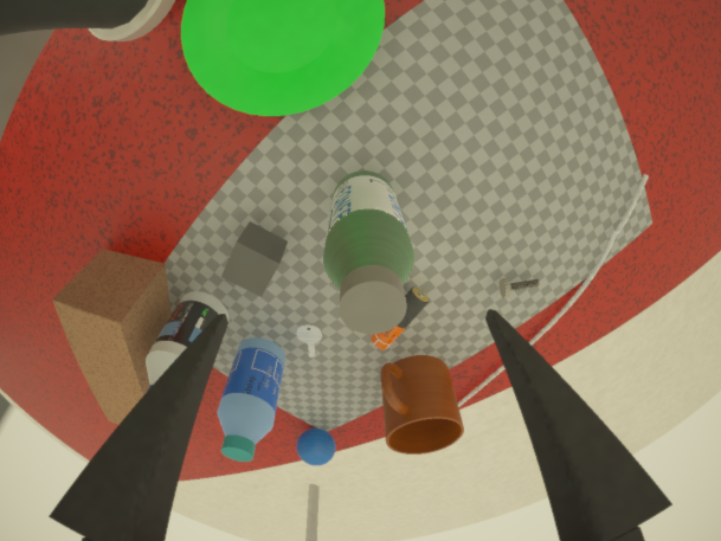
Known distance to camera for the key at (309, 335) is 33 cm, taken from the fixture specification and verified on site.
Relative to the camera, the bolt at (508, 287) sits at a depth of 28.7 cm.
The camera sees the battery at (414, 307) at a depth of 29.1 cm.
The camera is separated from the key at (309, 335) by 33 cm.
